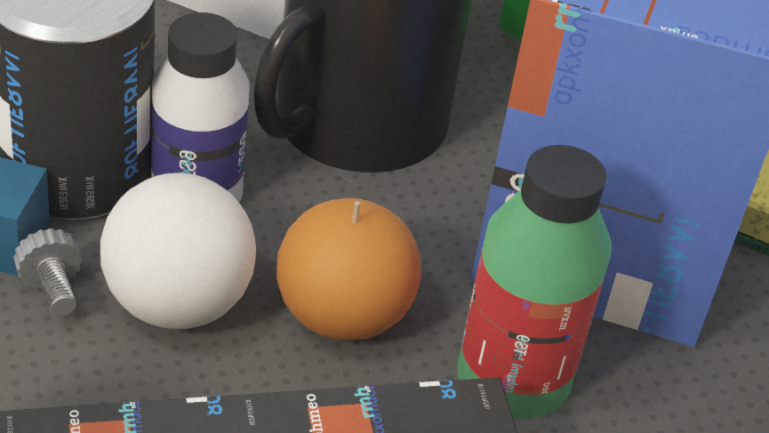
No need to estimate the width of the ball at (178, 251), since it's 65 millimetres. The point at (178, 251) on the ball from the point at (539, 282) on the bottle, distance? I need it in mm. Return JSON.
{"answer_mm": 146}
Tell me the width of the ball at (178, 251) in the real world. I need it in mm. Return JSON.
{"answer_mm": 65}
